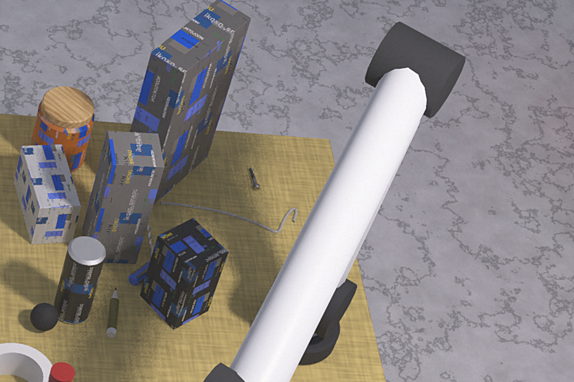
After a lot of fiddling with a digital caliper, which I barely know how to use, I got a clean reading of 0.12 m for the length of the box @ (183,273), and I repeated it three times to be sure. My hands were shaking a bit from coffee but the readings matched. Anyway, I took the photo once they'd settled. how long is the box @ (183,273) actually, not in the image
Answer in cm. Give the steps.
Physical size = 12.0 cm (as stated)
Answer: 12.0 cm
